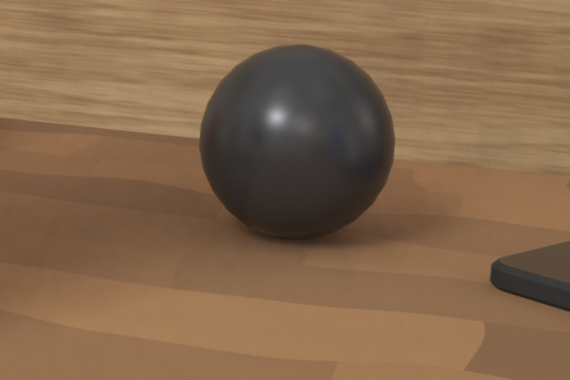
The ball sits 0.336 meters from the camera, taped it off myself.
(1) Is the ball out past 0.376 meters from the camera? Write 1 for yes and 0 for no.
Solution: 0
